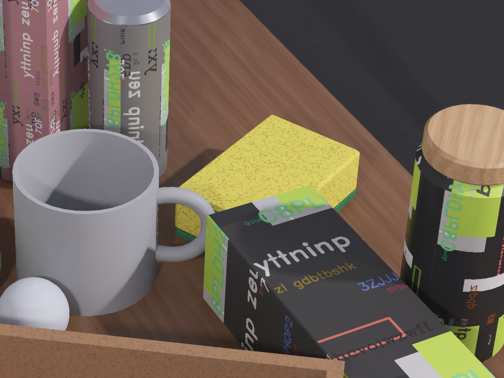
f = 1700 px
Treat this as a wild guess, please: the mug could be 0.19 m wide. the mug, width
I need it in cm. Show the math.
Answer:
Distance from the camera ≈ 103.1 cm
Edges: (15, 225), (206, 217)
Apparent size = √((206 - 15)² + (225 - 217)²) = 191 px
Physical size = distance from the camera · apparent size / focal length = 103.1 · 191 / 1700 = 11.6 cm
